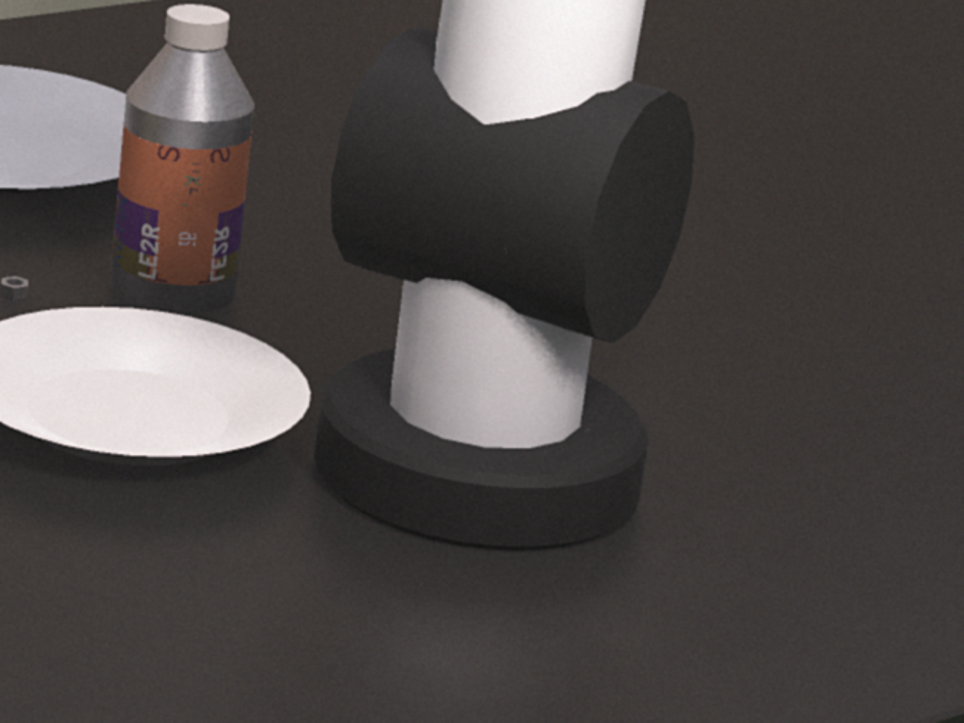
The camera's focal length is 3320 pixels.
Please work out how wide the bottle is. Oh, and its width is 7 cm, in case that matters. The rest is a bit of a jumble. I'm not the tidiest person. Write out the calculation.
Physical size = 7.0 cm, as given
No estimate is needed, so the answer is 7.0 cm.
